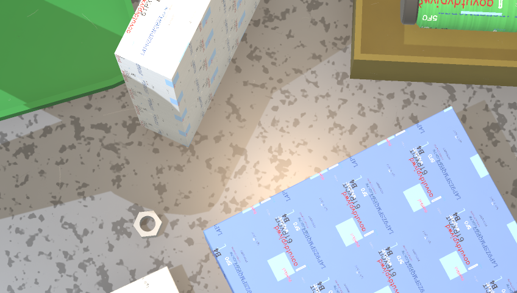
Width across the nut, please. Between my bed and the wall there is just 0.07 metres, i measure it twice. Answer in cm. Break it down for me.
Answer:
Distance from the camera ≈ 151.0 cm
Endpoints: (137, 232), (158, 217)
Span in the image = sqrt((158 - 137)^2 + (232 - 217)^2) = 26 px
Focal length ≈ 1470 px
Real span = distance from the camera * span in the image / focal length = 151.0 * 26 / 1470 = 2.7 cm
